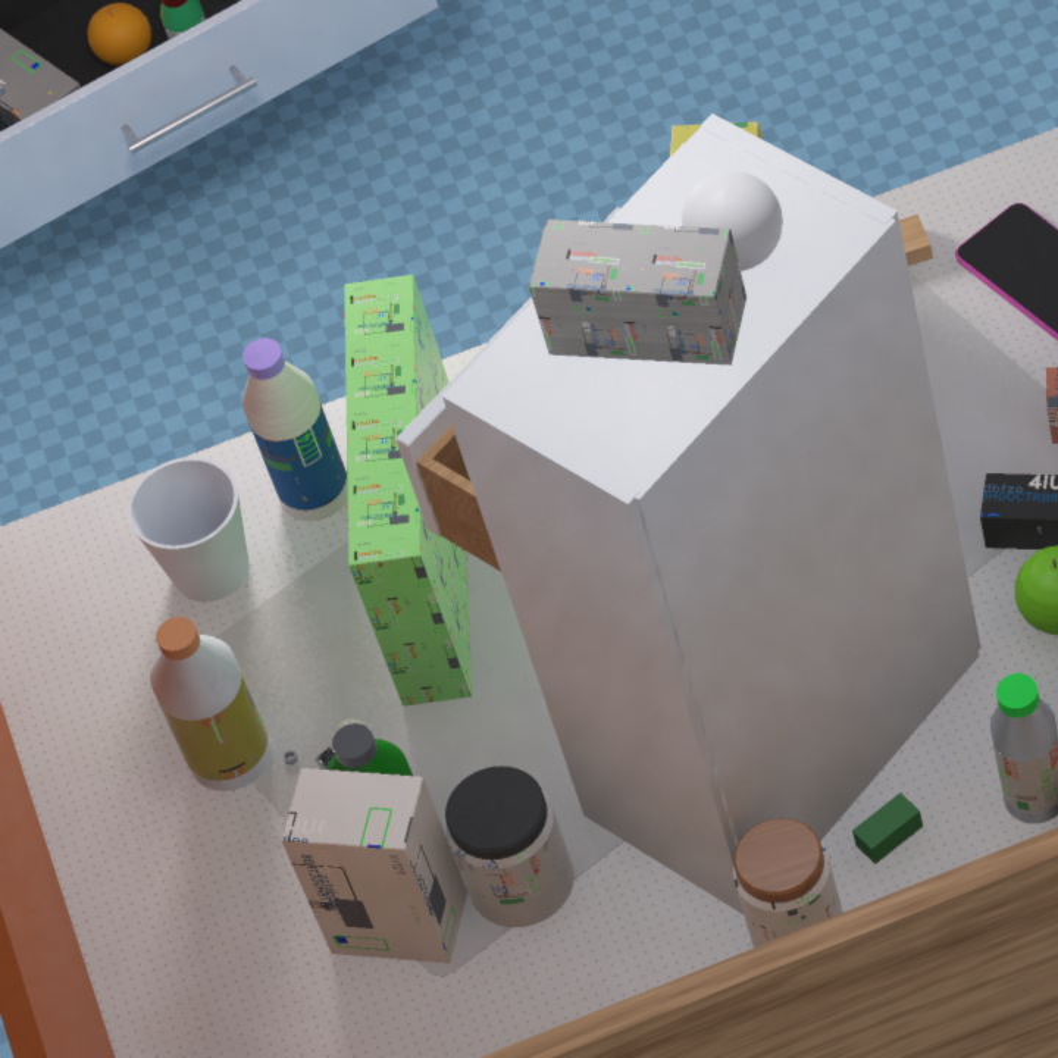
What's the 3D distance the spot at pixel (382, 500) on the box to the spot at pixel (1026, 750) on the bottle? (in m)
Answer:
Looks like 0.51 m.
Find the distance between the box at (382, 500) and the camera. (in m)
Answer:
Looks like 3.34 m.
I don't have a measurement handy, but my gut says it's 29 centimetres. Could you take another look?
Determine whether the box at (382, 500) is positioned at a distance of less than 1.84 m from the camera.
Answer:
No.
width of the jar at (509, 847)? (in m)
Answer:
Probably around 0.08 m.
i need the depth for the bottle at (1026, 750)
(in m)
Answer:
Maybe 3.26 m.
